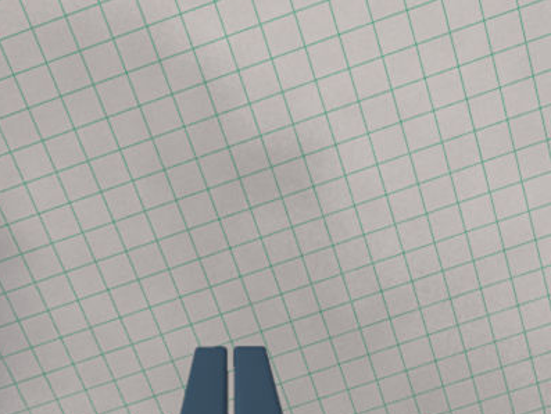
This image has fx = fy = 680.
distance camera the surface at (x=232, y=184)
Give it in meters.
The depth of the surface at (x=232, y=184) is 0.163 metres.
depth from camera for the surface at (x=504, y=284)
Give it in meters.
Along the camera's viewing axis, the surface at (x=504, y=284) is 0.178 metres out.
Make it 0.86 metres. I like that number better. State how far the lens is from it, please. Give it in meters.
The distance from the camera to the surface at (x=504, y=284) is 0.178 metres.
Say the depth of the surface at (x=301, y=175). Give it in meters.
The surface at (x=301, y=175) is at a depth of 0.164 metres.
